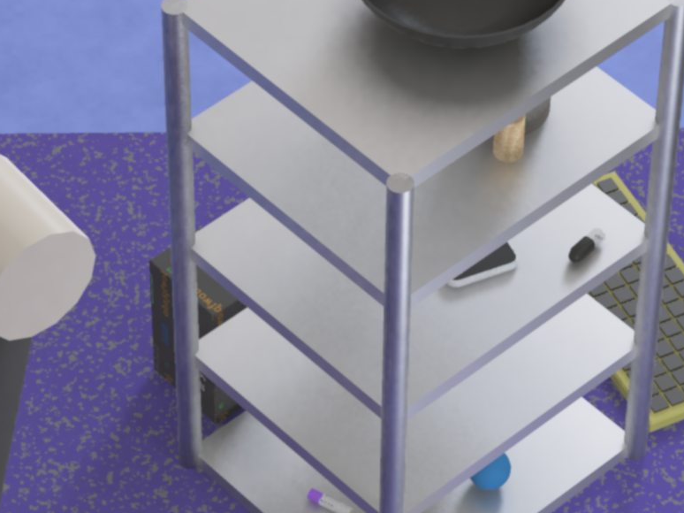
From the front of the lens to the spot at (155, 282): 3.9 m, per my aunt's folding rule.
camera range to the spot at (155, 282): 3.9 m
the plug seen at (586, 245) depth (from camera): 3.66 m
